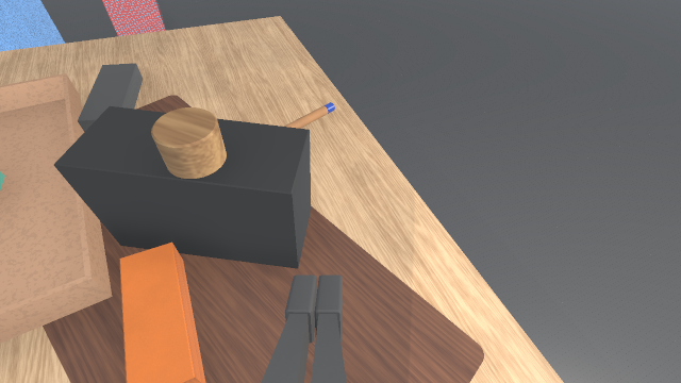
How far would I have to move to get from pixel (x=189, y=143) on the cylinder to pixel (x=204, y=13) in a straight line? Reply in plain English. 2268 mm
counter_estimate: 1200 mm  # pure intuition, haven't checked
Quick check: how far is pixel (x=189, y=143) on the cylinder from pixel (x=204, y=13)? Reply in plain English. The distance is about 2268 mm.
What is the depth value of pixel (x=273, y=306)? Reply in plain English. Roughly 252 mm from the viewpoint.
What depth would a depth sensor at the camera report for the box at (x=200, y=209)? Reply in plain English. It's roughly 224 mm from the lens.
